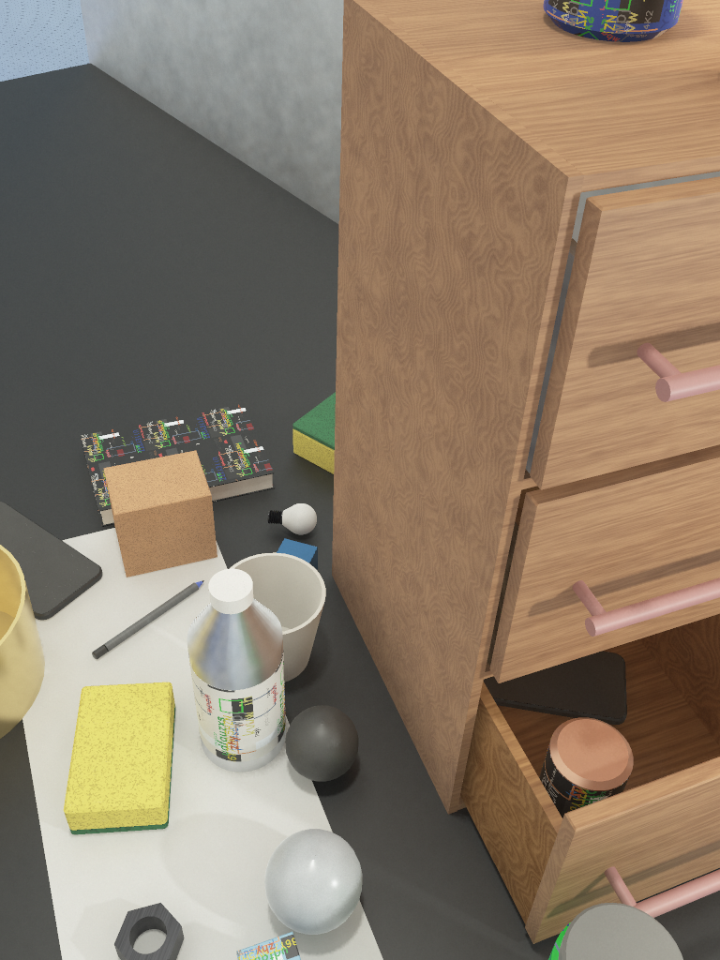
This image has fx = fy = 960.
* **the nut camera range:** 0.65 m
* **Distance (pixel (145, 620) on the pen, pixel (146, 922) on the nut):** 0.27 m
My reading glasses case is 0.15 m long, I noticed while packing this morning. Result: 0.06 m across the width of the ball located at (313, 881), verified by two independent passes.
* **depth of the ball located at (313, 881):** 0.58 m
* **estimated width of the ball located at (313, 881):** 0.06 m
